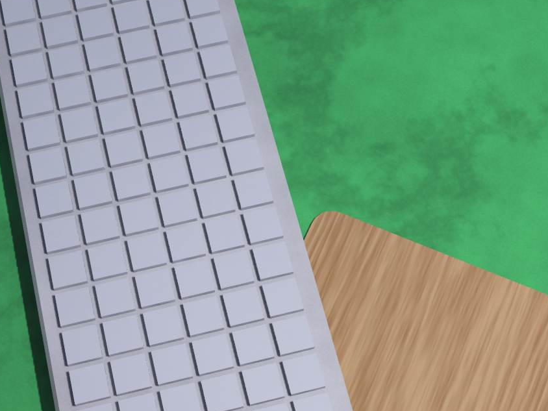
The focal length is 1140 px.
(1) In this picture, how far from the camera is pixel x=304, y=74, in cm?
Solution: 60.4
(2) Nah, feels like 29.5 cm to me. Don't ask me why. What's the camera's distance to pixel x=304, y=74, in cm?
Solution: 60.4
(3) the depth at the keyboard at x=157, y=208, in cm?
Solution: 55.4
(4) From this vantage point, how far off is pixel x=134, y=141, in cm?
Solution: 56.6
